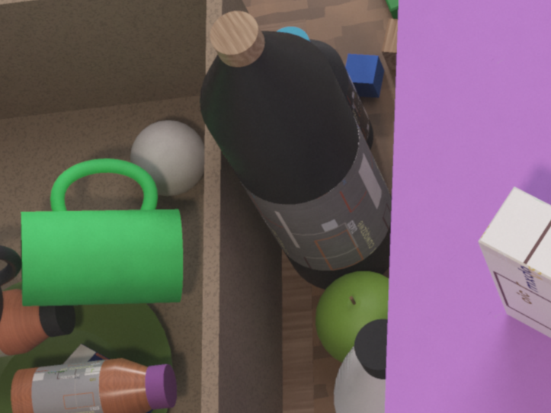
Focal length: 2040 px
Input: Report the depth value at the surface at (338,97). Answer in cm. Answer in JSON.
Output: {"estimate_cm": 130.4}
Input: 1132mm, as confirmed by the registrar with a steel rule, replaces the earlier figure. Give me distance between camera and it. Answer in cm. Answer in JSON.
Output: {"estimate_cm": 113.2}
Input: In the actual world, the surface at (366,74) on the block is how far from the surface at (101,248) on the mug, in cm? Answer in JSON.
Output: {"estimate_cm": 22.3}
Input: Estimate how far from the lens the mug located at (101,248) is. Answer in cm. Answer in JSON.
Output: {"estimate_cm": 122.3}
